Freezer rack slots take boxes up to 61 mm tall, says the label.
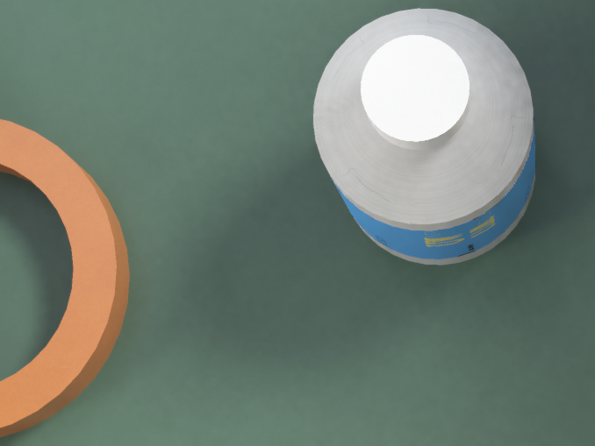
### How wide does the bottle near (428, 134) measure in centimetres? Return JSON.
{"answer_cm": 6.3}

